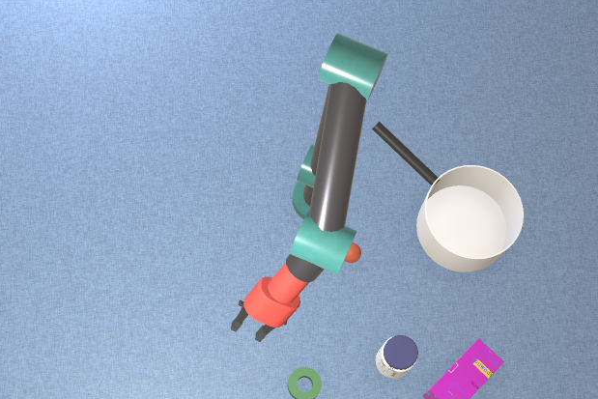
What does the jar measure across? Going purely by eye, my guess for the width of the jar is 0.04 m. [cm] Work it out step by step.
Distance ≈ 219.3 cm
Endpoints: (383, 343), (409, 369)
Span in the image = √((409 − 383)² + (369 − 343)²) = 37 px
Focal length ≈ 1130 px
Real span = distance × span in the image / focal length = 219.3 × 37 / 1130 = 7.2 cm
